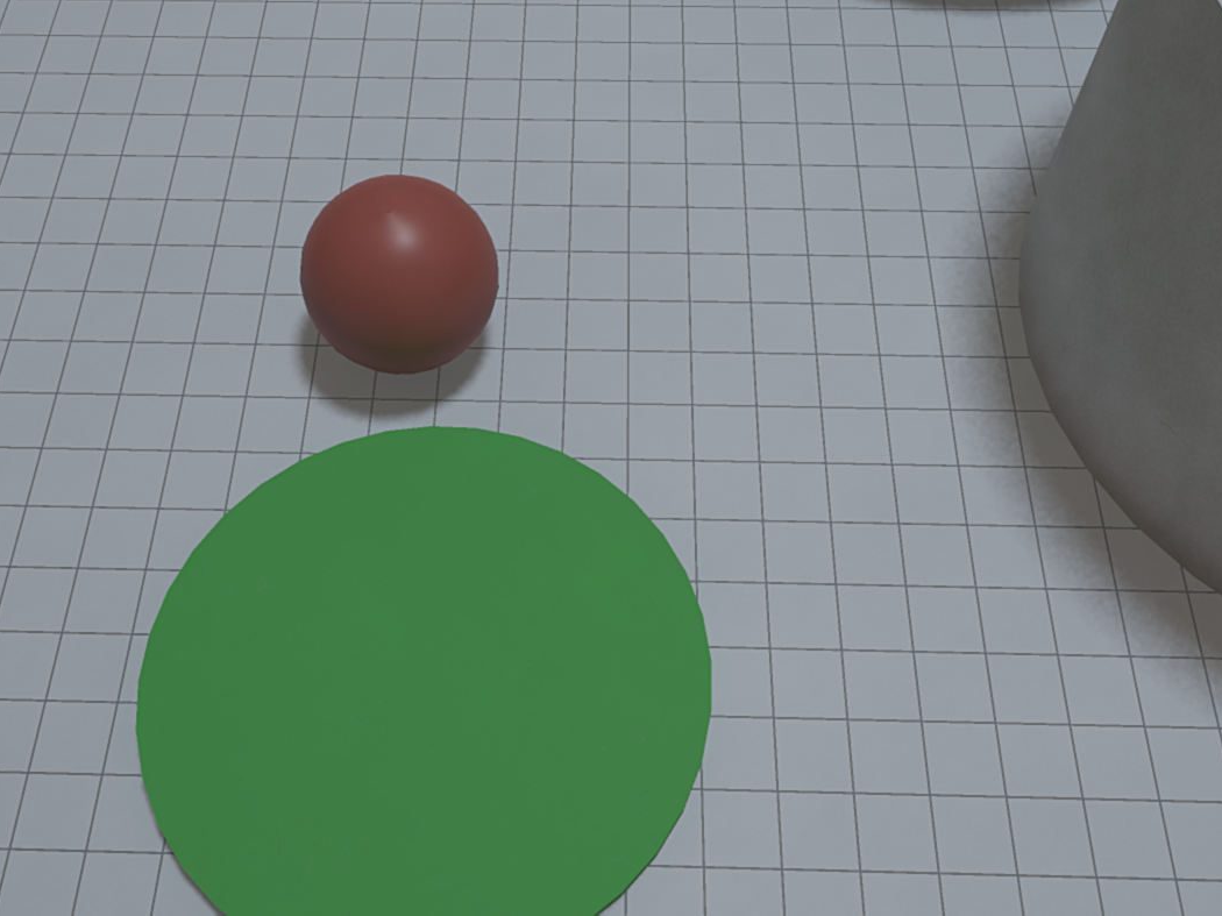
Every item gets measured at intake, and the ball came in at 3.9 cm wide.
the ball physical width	3.9 cm
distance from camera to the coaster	23.3 cm
